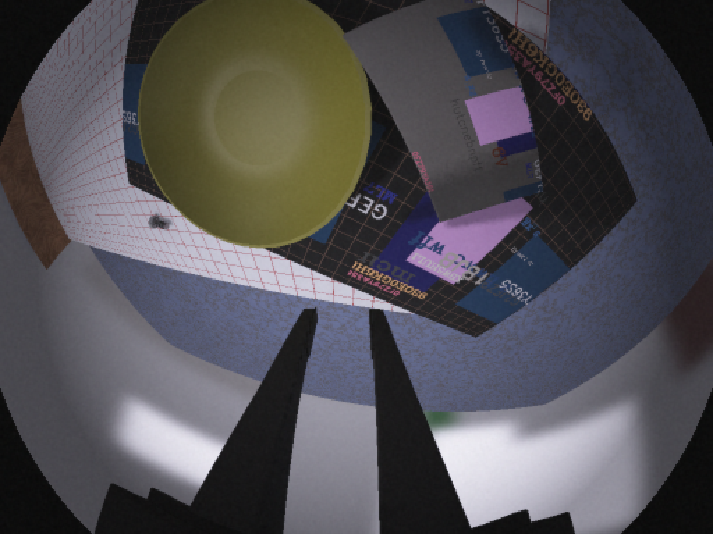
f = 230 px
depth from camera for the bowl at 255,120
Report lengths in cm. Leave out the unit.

13.7

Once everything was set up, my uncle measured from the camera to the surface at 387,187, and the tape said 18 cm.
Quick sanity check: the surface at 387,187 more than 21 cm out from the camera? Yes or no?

No.

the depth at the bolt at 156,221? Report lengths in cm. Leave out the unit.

23.8

